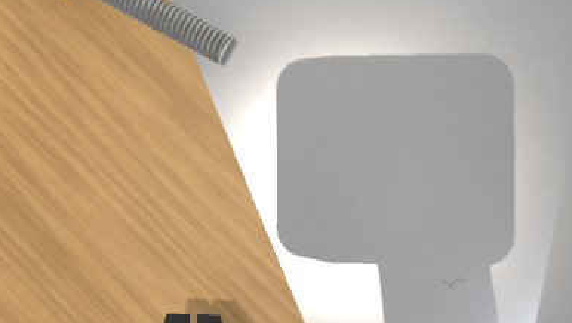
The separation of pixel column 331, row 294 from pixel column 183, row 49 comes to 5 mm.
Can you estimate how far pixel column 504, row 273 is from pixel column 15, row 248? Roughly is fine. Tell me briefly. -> 9 centimeters or so.
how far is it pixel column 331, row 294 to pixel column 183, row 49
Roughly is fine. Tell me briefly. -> About 5 centimeters, going by the photo. Is 5 mm a typo?
